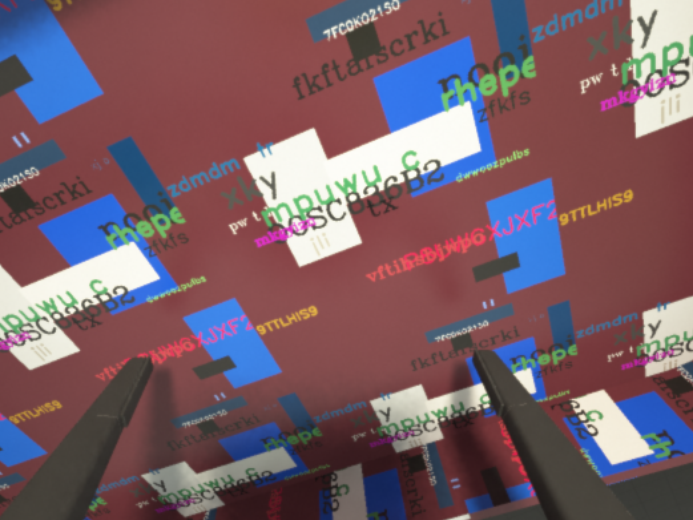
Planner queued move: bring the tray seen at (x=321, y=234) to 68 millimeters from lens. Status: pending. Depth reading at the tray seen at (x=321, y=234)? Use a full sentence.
Relative to the camera, the tray seen at (x=321, y=234) sits at a depth of 110 millimeters.
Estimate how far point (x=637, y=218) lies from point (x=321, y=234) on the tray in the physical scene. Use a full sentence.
A straight line from point (x=321, y=234) on the tray to point (x=637, y=218) would be 84 millimeters long.
